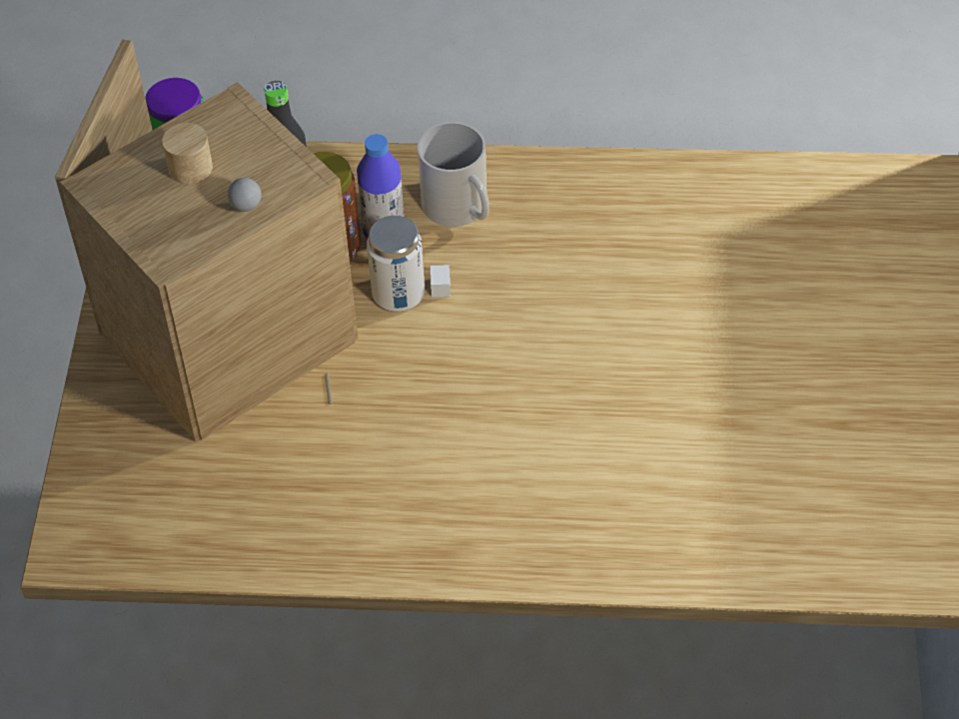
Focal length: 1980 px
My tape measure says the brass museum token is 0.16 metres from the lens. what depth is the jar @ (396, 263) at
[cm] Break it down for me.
Actual size: about 7.0 cm
Edge pixels: (368, 265), (422, 260)
Apparent size = sqrt((422 - 368)^2 + (265 - 260)^2) = 54 px
Depth = focal length * actual size / apparent size = 1980 * 7.0 / 54 = 256.7 cm
